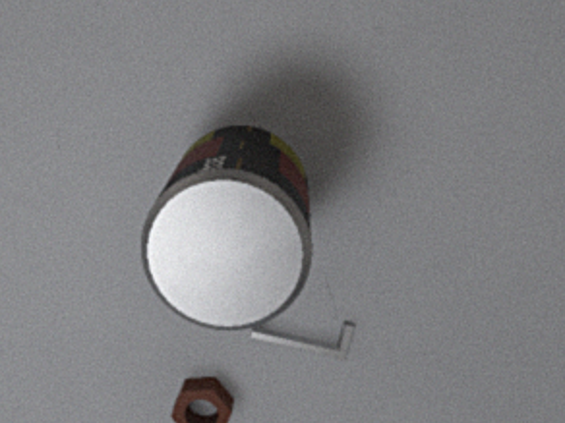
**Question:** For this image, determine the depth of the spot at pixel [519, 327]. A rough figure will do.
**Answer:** 47 centimeters

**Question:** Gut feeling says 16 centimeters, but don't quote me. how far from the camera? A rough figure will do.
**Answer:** 47 centimeters

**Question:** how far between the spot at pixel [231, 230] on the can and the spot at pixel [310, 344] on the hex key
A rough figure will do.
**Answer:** 15 centimeters

